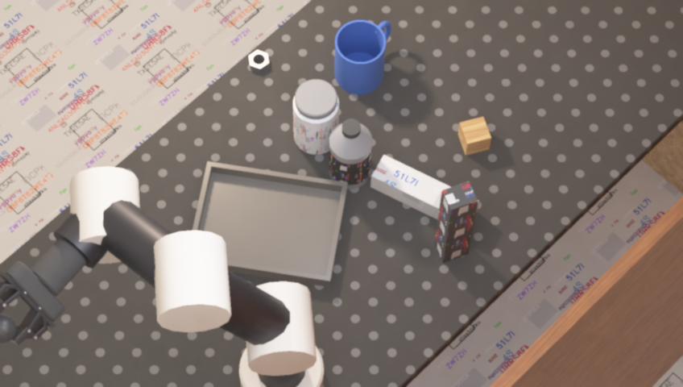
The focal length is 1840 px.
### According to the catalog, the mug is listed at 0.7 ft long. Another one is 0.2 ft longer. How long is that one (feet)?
0.9

